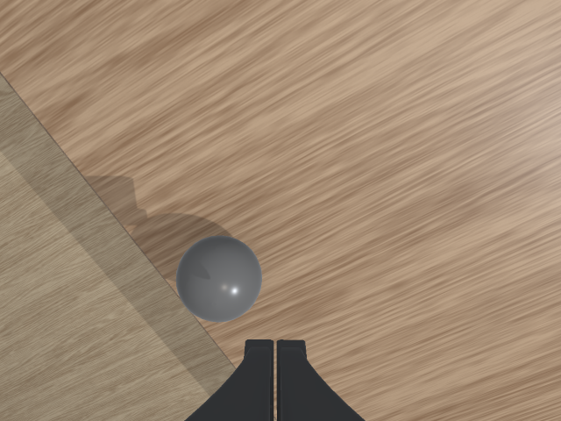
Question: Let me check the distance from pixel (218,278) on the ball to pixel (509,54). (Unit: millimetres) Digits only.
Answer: 151

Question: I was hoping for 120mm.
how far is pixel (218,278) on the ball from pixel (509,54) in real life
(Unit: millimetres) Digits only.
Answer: 151

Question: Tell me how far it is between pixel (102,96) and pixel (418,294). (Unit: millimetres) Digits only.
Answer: 182

